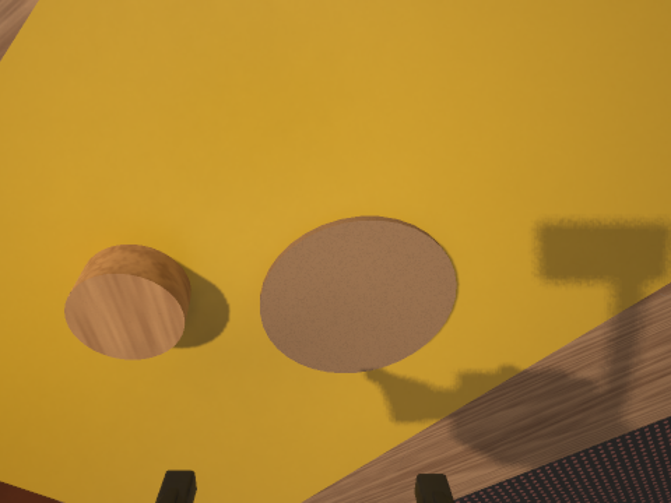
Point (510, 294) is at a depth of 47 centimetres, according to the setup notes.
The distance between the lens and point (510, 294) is 47 centimetres.
